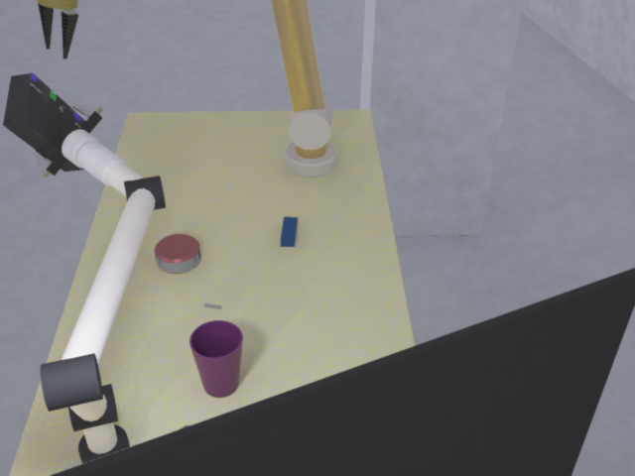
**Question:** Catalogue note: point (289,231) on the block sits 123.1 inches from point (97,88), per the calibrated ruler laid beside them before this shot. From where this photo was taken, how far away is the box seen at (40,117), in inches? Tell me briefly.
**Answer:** Depth: 55.4 inches.

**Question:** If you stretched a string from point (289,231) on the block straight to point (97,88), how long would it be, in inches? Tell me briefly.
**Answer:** 123.1 inches

